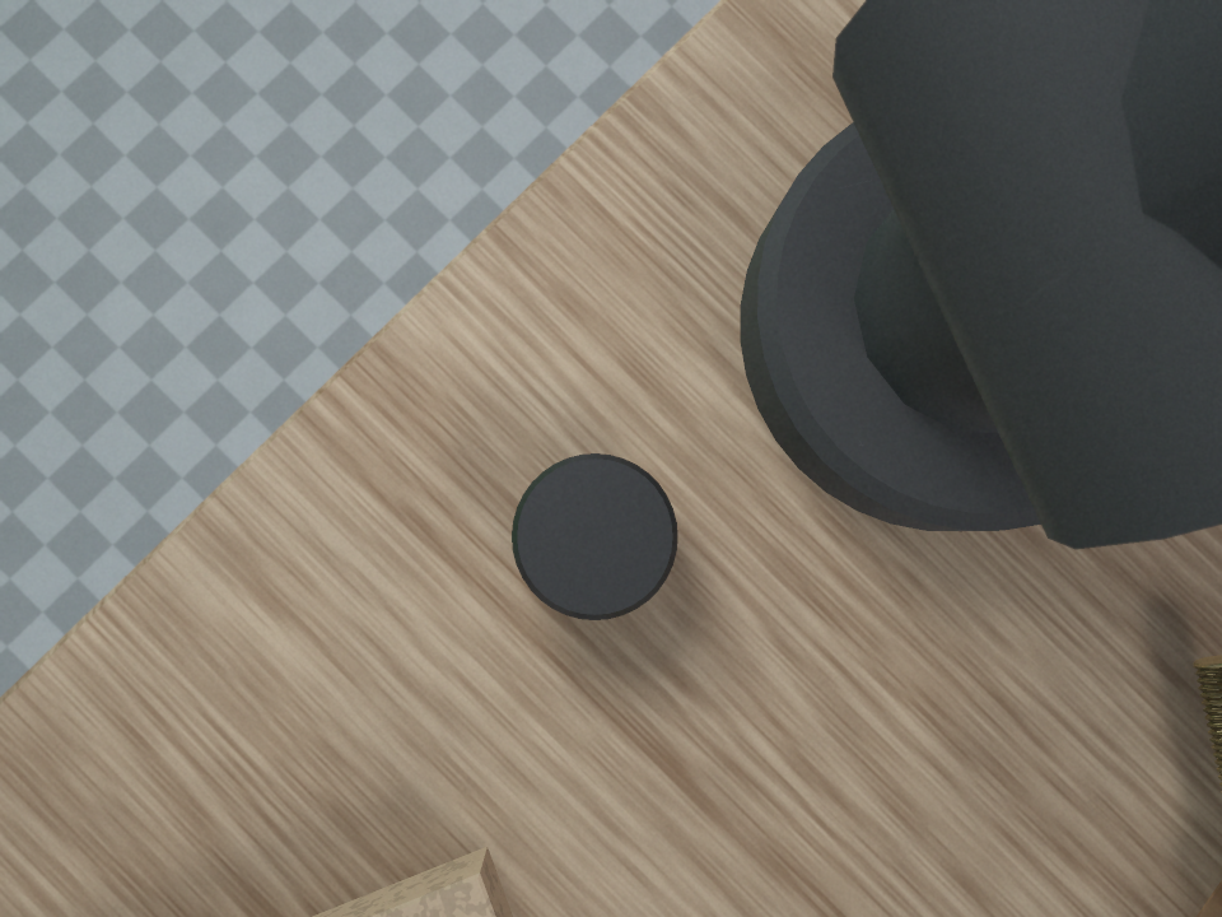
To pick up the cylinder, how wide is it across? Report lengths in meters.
0.04
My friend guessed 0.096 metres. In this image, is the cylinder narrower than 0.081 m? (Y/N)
Y
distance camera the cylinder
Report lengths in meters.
0.253
